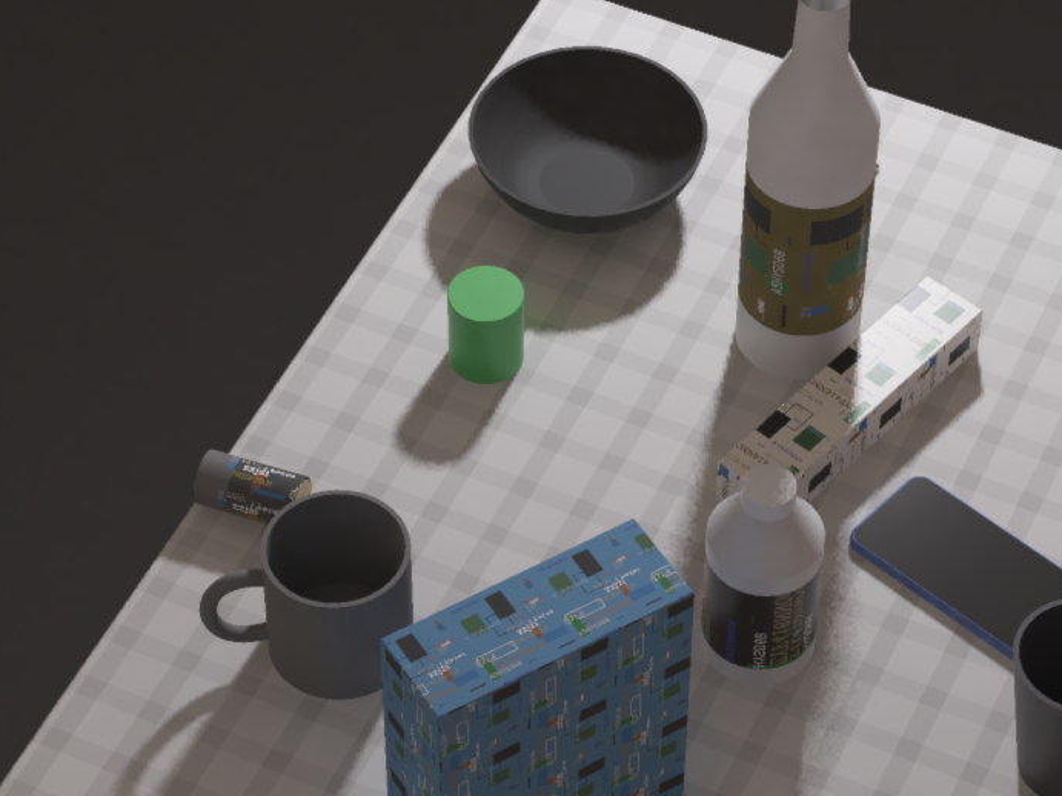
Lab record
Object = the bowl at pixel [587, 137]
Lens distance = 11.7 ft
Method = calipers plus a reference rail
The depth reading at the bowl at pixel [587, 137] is 11.7 ft.
